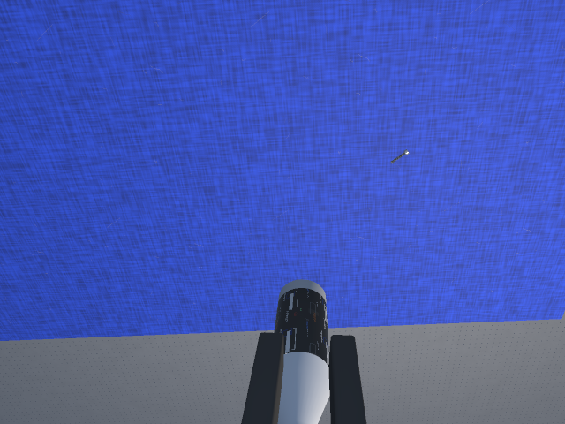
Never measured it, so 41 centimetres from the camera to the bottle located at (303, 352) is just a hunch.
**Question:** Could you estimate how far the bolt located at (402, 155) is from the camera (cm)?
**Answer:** 29.8

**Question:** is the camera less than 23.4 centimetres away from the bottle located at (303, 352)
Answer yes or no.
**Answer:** No

